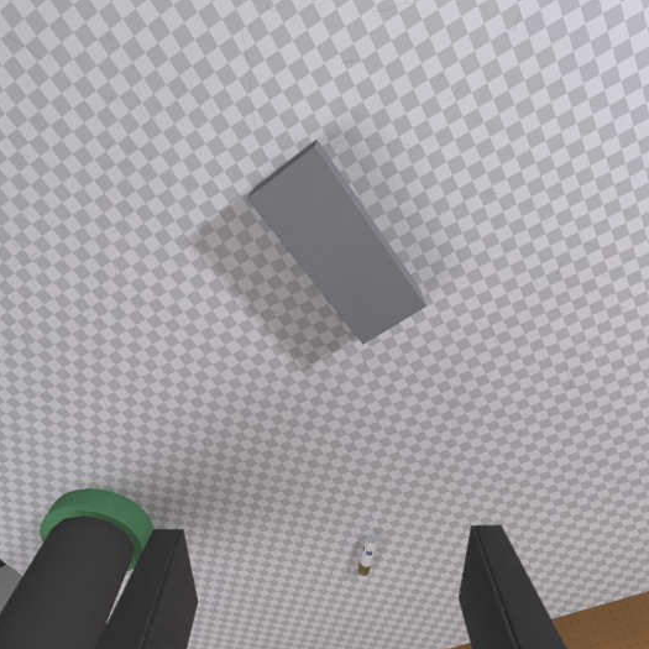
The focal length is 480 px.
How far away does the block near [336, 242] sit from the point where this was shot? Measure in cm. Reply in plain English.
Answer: The range from the camera to the block near [336, 242] is 26.6 centimetres.
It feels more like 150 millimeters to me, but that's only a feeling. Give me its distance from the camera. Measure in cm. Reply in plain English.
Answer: The block near [336, 242] sits 26.6 centimetres from the camera.
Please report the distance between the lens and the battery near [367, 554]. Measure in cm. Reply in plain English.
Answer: The range from the camera to the battery near [367, 554] is 41.7 centimetres.
